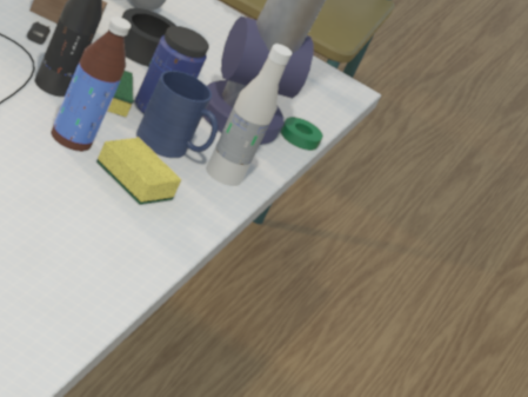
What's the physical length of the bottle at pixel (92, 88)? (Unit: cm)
22 cm.
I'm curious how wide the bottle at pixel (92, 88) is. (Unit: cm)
6 cm.
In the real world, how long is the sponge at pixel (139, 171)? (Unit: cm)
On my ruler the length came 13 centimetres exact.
13 cm.
